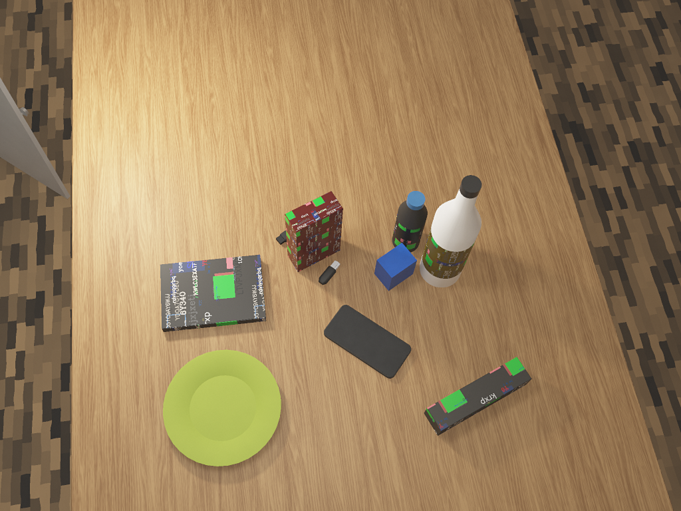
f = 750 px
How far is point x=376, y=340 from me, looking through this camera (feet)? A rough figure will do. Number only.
4

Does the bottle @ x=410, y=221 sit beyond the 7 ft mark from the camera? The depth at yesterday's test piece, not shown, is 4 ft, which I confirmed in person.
No

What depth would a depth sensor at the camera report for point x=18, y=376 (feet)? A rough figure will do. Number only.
7

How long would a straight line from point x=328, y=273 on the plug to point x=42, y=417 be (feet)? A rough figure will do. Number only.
4

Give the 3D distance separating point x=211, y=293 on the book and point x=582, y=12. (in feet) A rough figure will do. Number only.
7

